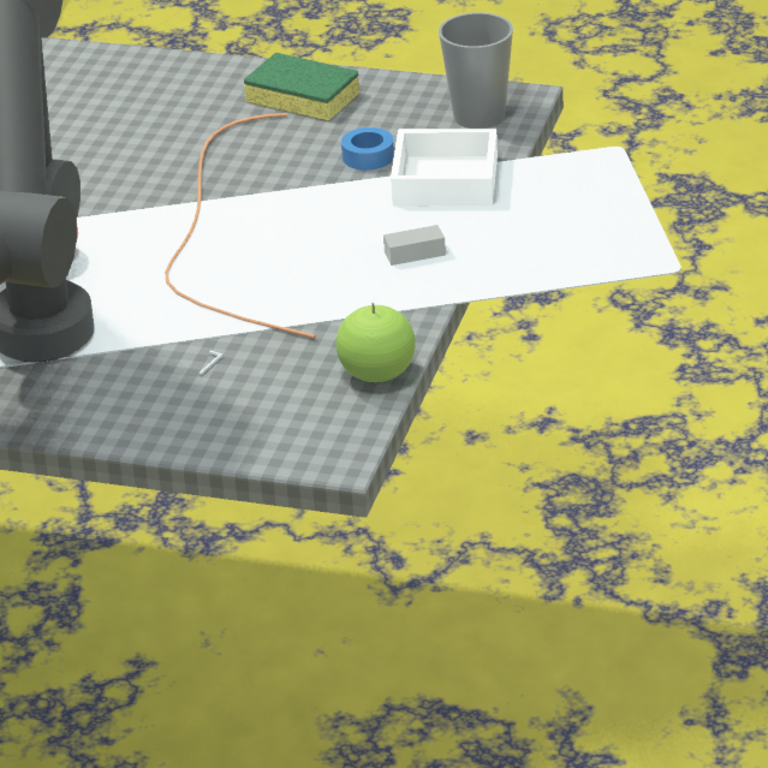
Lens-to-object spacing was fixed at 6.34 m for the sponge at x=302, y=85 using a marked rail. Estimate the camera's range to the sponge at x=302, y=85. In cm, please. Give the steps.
Depth = 634.0 cm (given)
So the depth is 634.0 cm.
